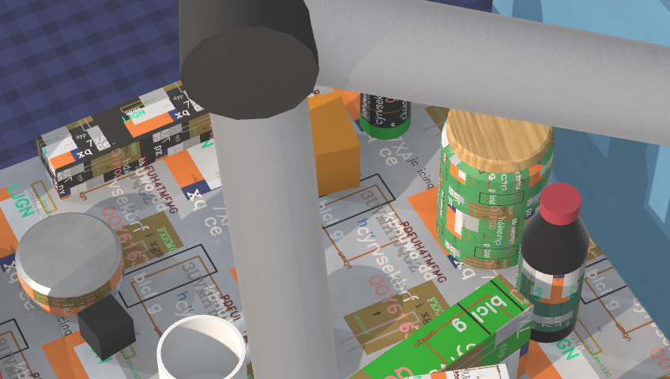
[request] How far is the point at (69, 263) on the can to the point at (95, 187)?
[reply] 0.11 meters
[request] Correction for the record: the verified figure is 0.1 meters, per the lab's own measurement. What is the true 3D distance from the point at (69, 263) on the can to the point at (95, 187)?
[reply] 0.1 meters
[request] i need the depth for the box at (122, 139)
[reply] 1.49 meters
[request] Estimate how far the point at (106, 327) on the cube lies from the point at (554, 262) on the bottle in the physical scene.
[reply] 0.31 meters
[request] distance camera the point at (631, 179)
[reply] 1.55 meters
